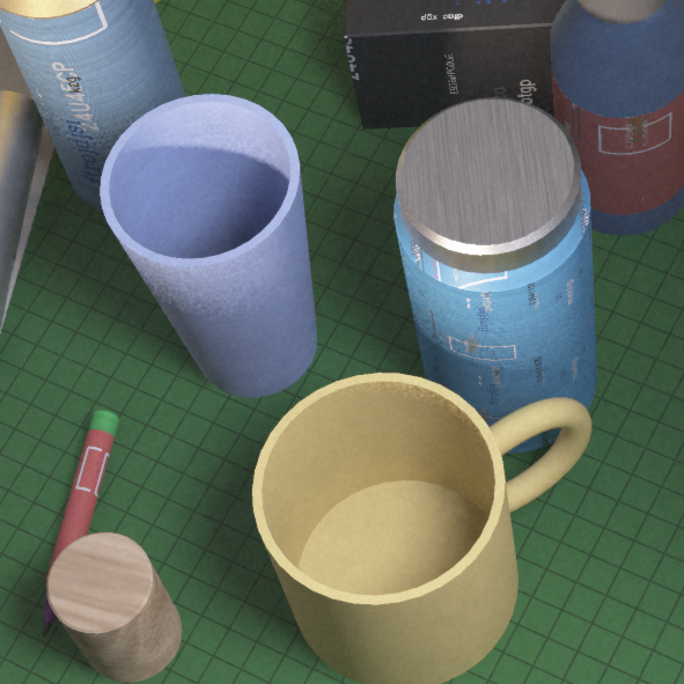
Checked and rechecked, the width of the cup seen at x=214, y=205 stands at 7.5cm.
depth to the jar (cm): 76.9
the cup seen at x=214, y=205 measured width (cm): 7.5
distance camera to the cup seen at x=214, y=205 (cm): 91.6
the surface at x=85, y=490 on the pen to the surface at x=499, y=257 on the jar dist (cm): 25.1
